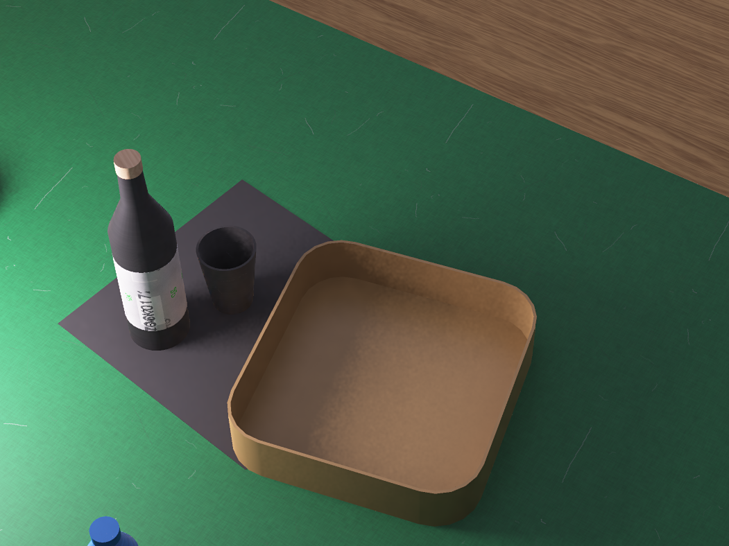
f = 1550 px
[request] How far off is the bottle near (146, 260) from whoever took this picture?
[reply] approximately 5.9 feet
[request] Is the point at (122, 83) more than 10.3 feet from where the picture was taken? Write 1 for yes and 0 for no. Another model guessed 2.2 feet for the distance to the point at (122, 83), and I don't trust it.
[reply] 0
